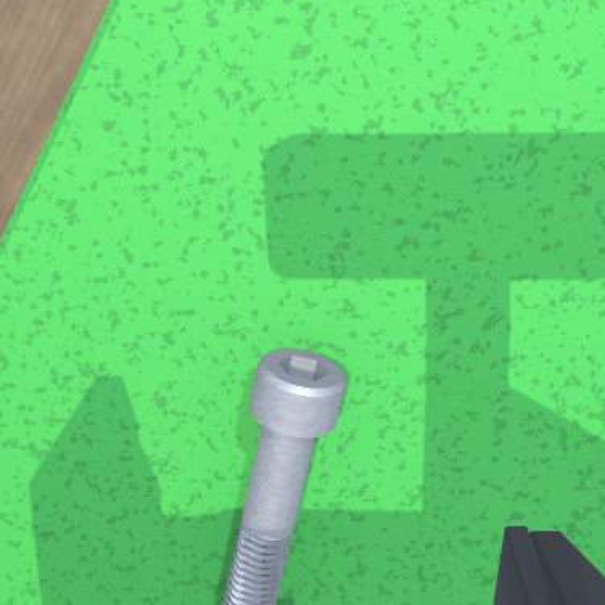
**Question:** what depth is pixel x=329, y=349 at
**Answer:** 180 millimetres

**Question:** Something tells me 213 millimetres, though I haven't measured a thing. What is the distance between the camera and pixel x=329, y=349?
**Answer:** 180 millimetres

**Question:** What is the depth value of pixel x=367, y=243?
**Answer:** 171 millimetres

